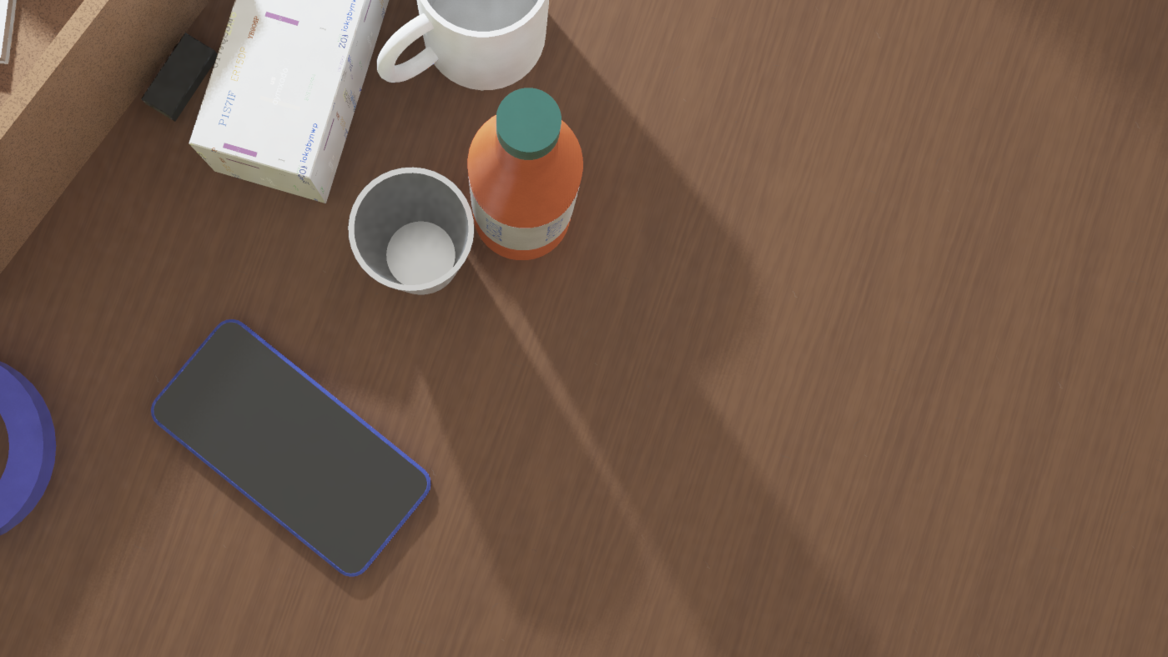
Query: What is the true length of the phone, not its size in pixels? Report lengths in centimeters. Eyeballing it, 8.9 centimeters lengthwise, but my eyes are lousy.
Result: About 16 centimeters.
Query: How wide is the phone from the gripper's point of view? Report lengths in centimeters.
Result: About 7.7 centimeters.
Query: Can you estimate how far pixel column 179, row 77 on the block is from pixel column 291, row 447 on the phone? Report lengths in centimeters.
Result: About 23.3 centimeters.
